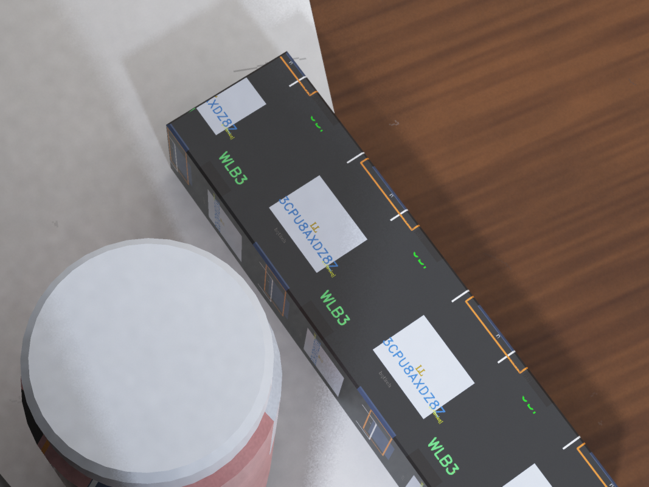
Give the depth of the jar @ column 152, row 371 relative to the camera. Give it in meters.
0.308 m
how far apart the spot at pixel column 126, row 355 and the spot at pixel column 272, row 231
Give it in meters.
0.113 m
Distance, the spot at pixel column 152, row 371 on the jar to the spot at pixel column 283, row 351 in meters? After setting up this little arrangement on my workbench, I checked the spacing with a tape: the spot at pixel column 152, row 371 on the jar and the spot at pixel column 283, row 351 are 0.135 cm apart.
It looks closer to 0.135 m, so I'd double-check that 0.135 cm.
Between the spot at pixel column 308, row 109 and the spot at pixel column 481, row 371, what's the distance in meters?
0.094 m
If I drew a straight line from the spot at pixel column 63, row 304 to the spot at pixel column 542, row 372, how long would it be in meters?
0.186 m
